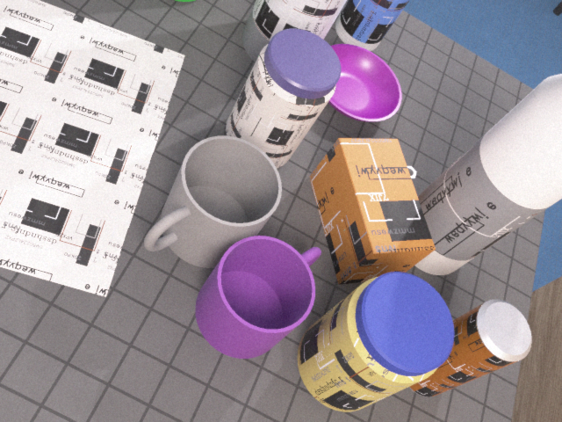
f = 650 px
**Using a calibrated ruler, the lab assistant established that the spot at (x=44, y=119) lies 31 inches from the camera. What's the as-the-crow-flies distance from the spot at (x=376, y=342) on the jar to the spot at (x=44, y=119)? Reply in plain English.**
The spot at (x=376, y=342) on the jar and the spot at (x=44, y=119) are 19 inches apart.

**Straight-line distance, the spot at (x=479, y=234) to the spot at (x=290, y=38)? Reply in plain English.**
The direct distance between the spot at (x=479, y=234) and the spot at (x=290, y=38) works out to 13 inches.

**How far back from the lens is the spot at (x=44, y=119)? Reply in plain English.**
The spot at (x=44, y=119) sits 31 inches from the camera.

